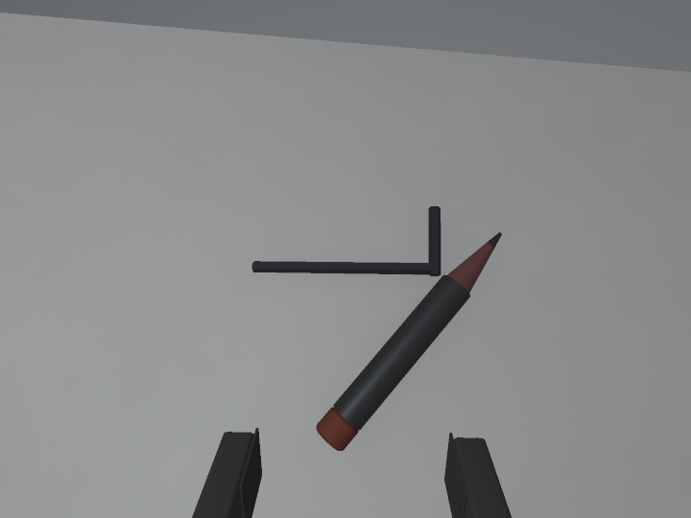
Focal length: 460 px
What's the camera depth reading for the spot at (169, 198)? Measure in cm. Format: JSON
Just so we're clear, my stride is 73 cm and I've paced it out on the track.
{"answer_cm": 22}

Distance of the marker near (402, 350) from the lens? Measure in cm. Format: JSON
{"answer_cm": 17}

